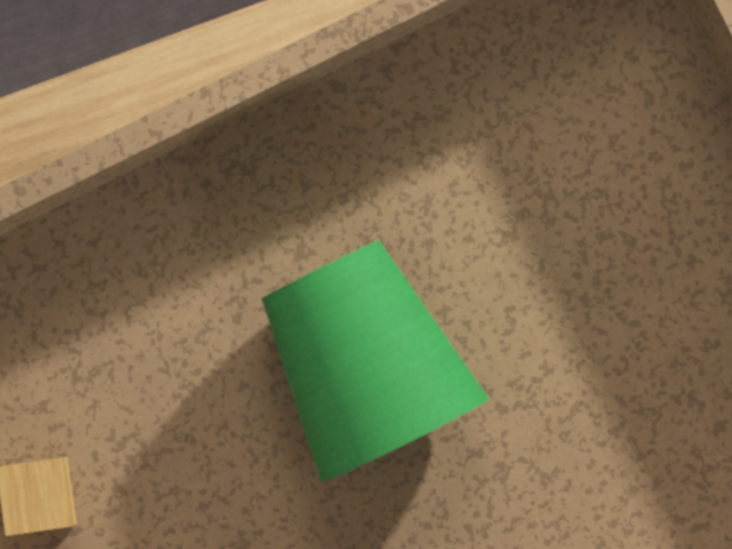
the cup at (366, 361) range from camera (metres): 1.37
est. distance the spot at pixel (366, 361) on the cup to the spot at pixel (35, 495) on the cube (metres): 0.15
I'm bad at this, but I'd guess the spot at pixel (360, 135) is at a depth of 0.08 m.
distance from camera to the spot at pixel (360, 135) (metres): 1.44
